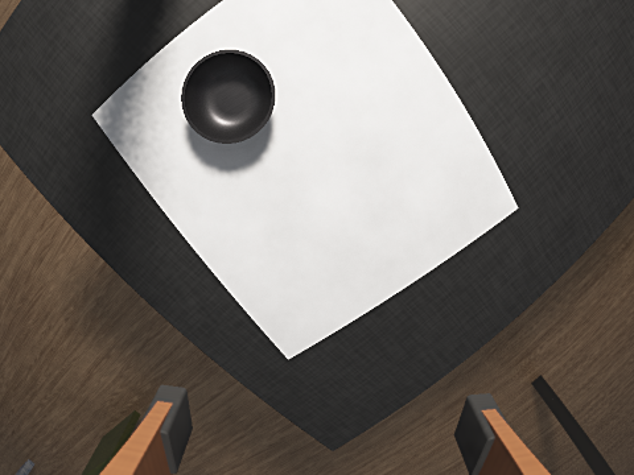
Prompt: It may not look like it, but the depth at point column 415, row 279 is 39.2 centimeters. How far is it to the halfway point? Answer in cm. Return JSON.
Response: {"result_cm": 19.6}

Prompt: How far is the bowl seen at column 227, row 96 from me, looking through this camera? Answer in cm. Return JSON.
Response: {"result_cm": 33}

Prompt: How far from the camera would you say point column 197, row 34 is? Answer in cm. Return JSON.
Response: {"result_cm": 31.5}

